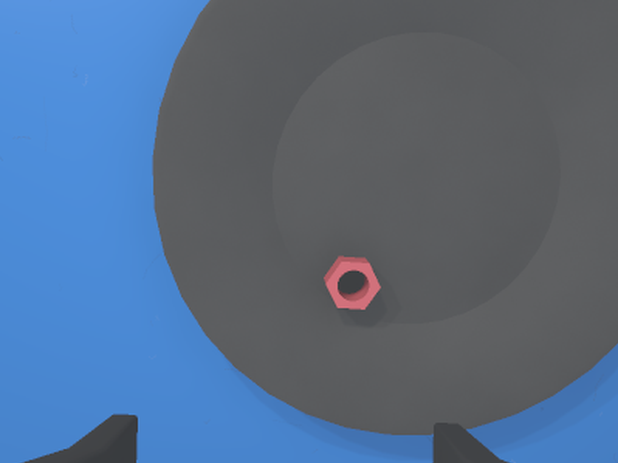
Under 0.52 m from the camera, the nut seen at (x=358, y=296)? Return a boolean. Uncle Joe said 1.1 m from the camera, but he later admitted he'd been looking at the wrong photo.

true

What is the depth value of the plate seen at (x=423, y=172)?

approx. 0.19 m

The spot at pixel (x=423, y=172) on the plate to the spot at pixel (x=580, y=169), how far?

approx. 0.06 m

